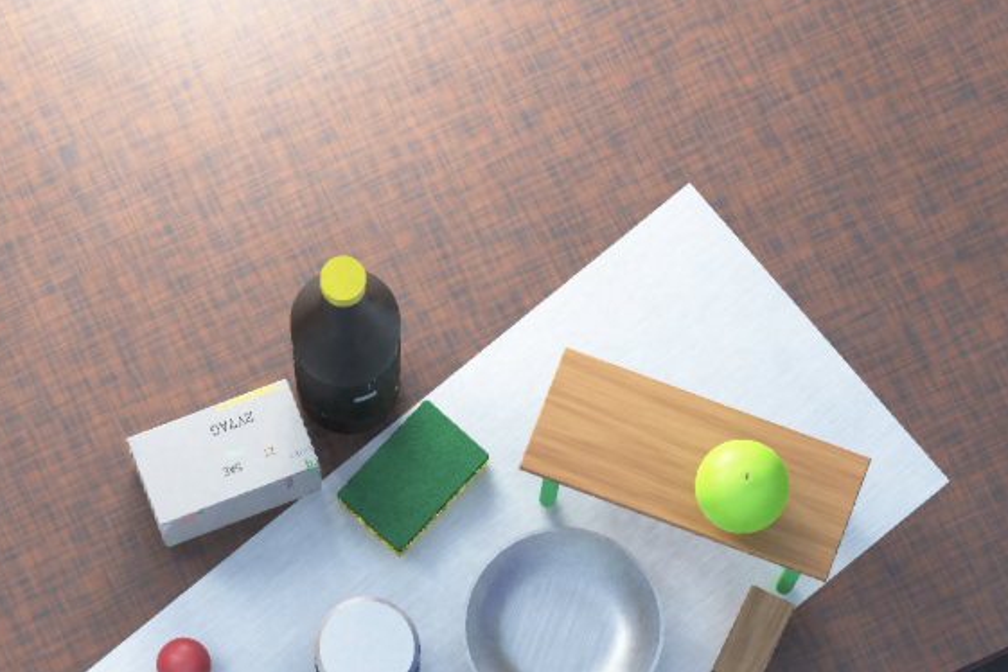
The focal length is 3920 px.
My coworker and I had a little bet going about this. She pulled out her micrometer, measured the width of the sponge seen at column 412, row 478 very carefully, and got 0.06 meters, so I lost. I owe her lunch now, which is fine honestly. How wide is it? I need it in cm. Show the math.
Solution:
Actual size = 6.0 cm (as stated)
Answer: 6.0 cm
